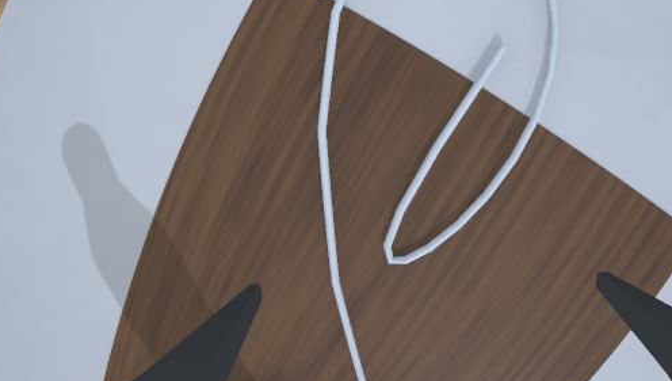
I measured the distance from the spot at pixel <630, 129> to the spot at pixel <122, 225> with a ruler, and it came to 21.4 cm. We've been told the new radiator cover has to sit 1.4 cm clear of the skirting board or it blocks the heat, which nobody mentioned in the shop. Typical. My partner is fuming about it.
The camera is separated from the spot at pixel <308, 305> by 18.5 cm.
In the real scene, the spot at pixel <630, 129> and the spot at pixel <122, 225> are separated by 21.4 cm, point to point.
